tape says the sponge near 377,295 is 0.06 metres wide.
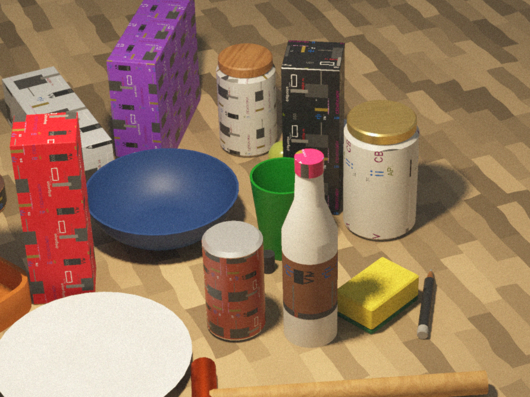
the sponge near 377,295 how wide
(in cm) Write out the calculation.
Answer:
Real size ≈ 6.0 cm (from the question)
There's nothing to calculate: the width is 6.0 cm.
